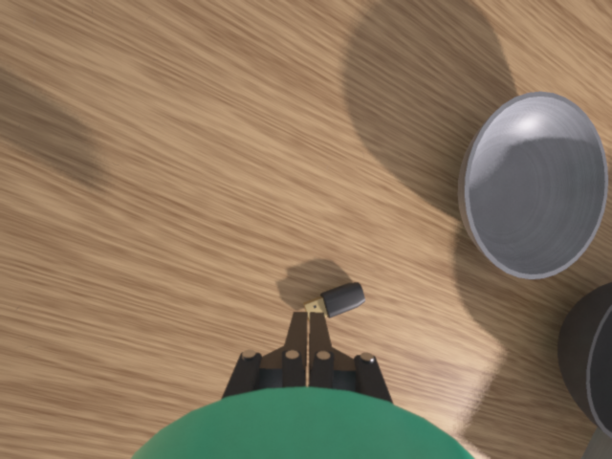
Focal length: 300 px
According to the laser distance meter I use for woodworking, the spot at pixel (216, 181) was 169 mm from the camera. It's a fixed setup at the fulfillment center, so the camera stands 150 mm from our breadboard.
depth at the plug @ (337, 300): 181 mm
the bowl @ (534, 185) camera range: 223 mm
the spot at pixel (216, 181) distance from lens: 169 mm
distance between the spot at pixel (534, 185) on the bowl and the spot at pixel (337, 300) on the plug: 173 mm
